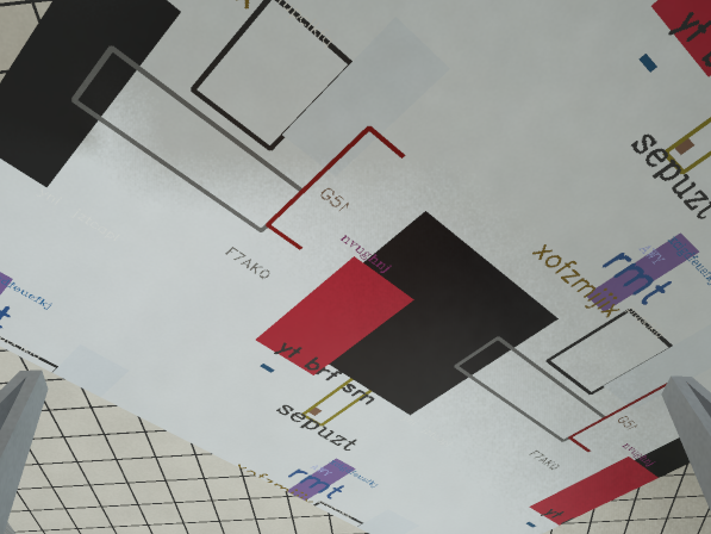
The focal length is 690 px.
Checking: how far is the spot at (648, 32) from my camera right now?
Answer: 13 centimeters
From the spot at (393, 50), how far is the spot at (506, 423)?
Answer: 12 centimeters
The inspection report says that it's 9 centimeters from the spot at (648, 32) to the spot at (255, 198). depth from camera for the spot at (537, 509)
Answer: 25 centimeters
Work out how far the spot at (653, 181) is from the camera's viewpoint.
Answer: 16 centimeters
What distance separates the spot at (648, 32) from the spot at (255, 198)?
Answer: 9 centimeters
